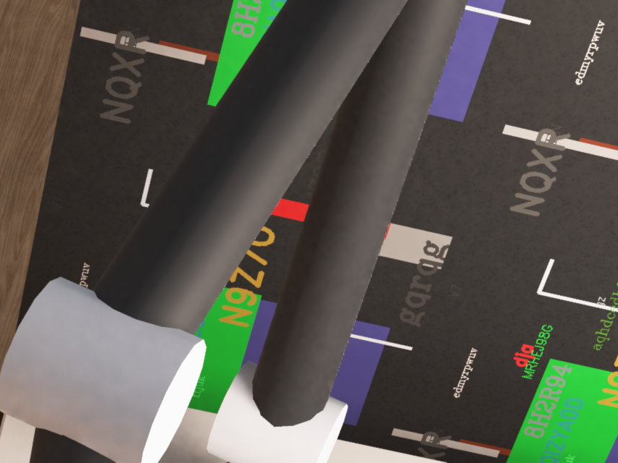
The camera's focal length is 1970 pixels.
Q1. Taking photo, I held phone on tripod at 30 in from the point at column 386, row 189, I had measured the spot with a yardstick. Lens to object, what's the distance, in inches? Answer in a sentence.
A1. The point at column 386, row 189 sits 30 in from the camera.

